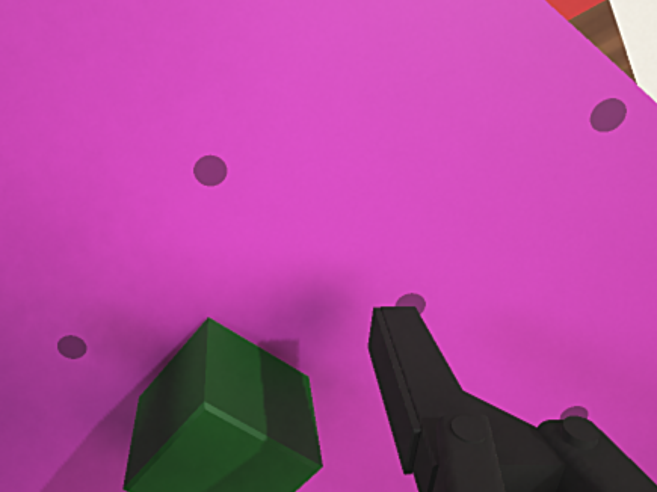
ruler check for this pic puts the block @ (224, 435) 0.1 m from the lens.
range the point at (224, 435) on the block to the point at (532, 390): 0.06 m
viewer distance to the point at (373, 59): 0.1 m
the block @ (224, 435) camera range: 0.1 m
